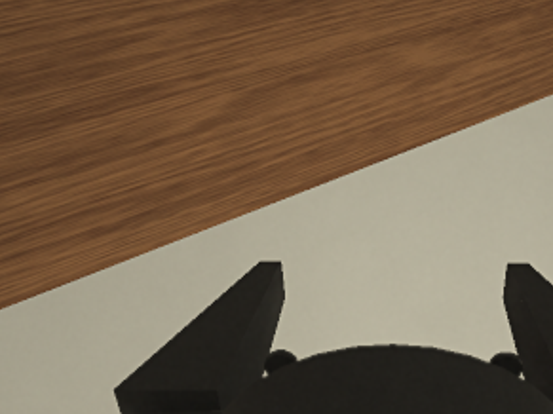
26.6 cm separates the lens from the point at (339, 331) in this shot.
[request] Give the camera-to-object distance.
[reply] 26.6 cm
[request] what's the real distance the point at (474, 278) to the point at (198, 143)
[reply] Around 17 cm
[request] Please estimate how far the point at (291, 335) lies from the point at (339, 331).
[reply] Around 2.5 cm
